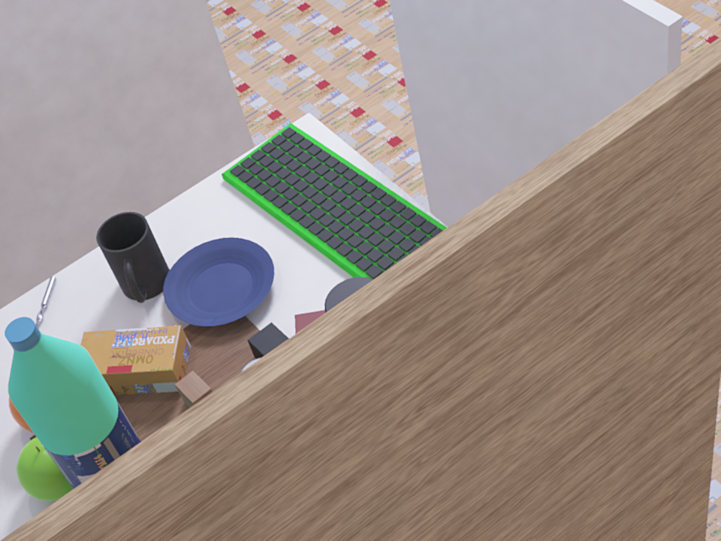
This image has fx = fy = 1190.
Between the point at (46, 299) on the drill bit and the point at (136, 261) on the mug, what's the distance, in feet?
0.5 feet.
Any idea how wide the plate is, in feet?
0.5 feet.
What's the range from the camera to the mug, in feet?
4.9 feet.
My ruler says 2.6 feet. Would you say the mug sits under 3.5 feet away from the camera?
Yes.
